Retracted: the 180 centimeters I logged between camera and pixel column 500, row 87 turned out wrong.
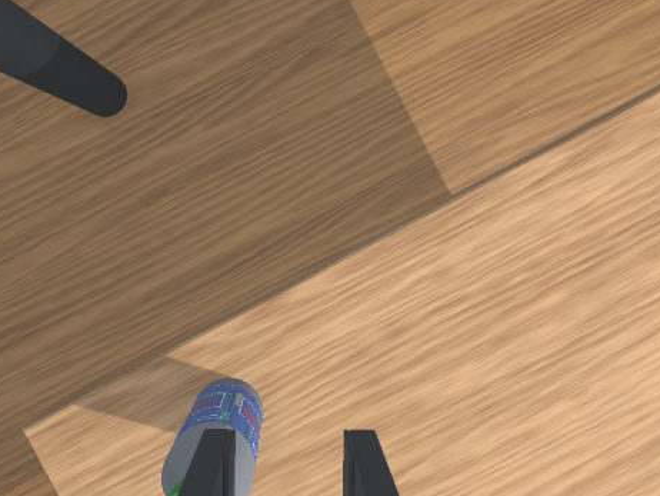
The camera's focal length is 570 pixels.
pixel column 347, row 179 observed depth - 117.5 centimeters
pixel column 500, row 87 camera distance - 117.9 centimeters
